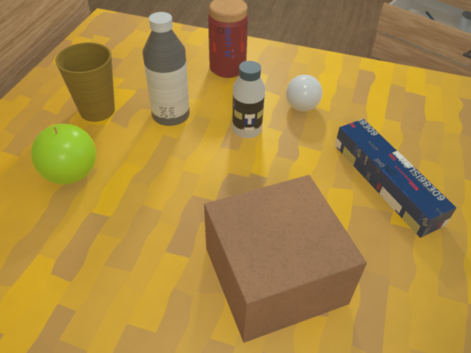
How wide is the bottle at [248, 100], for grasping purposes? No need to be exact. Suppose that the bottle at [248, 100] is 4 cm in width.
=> 4 cm.
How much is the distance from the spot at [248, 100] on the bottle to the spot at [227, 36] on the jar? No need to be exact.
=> Approximately 14 cm.
